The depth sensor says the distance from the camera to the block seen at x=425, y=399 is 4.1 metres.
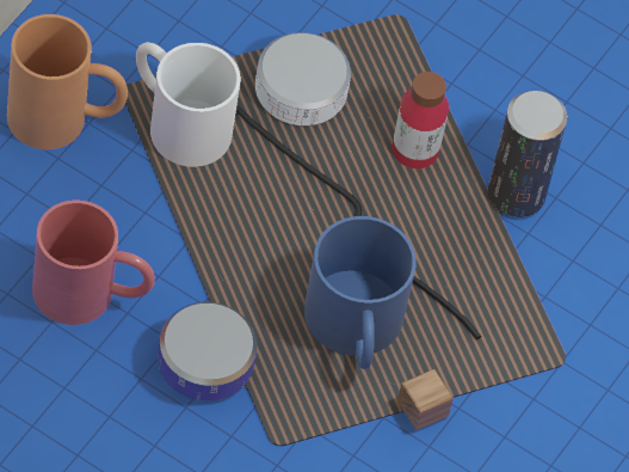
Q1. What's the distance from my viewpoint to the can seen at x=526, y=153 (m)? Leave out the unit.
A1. 4.17

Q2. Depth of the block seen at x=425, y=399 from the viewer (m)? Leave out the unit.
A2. 4.1

